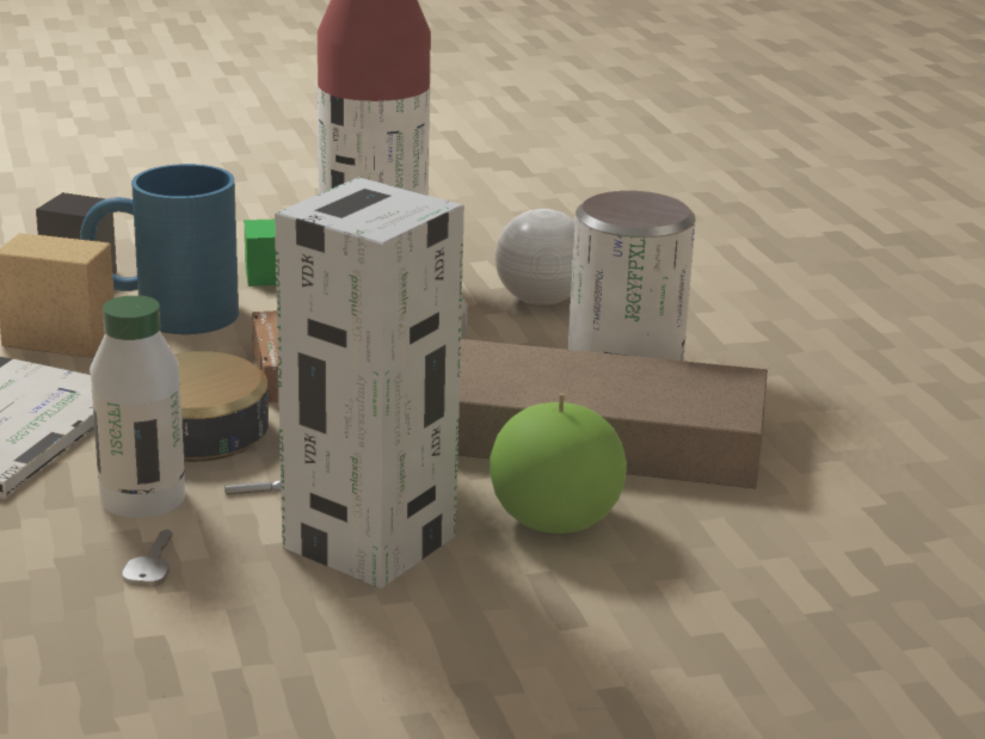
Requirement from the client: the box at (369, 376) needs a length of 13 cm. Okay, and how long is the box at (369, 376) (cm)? 20.4
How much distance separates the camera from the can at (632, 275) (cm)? 108.7
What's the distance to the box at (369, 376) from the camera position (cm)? 86.9
